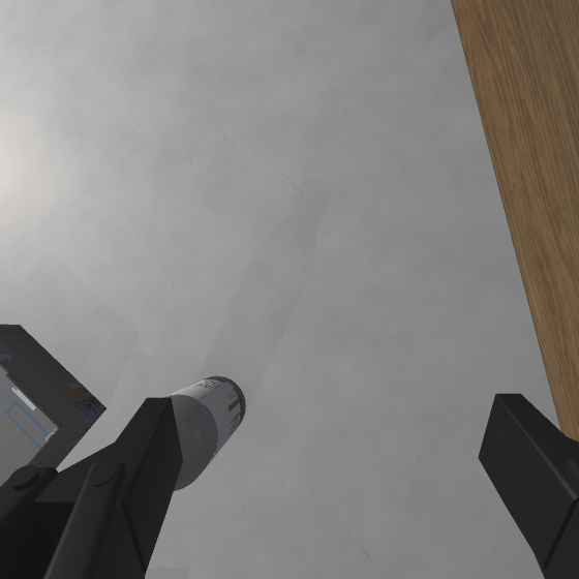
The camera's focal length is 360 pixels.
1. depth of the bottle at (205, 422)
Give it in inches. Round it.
9
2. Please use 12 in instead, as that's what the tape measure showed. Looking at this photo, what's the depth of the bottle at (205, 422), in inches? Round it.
12
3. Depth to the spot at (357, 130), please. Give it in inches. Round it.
19
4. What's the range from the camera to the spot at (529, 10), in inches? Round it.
71
